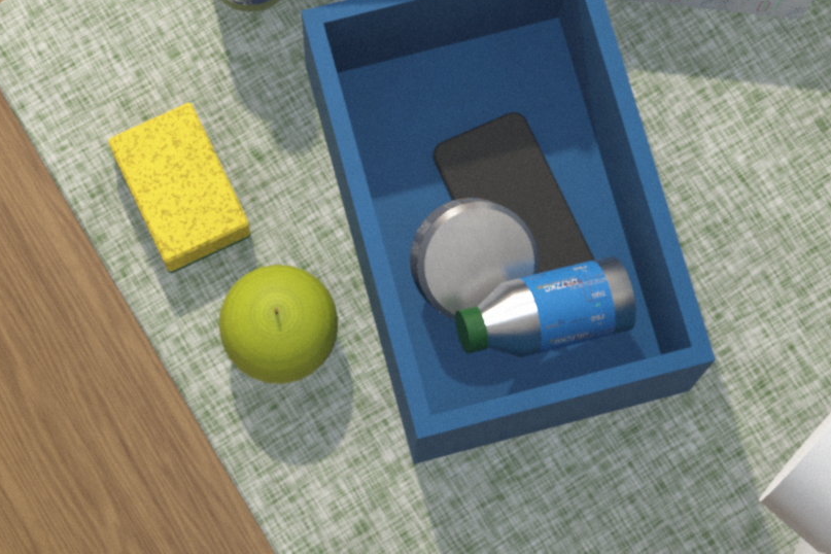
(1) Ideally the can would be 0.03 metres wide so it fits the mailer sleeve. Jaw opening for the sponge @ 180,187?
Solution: Roughly 0.06 metres.
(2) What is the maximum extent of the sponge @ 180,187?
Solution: Roughly 0.1 metres.
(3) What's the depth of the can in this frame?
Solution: Roughly 1.52 metres.
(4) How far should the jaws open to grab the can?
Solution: Roughly 0.08 metres.
